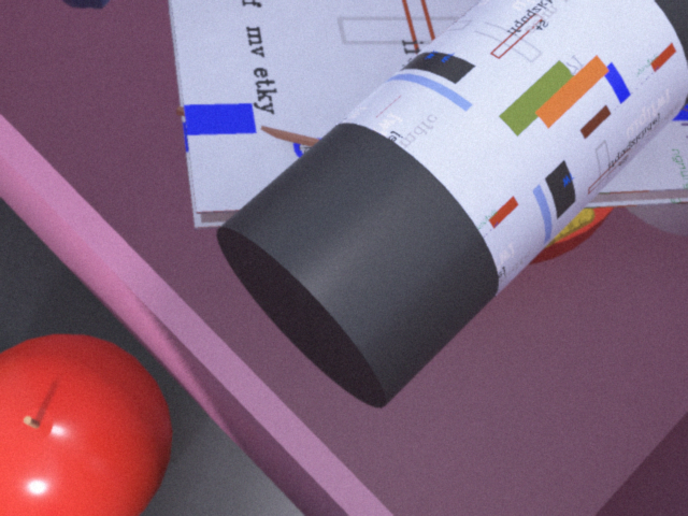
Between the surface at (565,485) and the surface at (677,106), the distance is 19 cm.
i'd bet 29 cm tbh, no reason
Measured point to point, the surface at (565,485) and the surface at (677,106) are 19 cm apart.
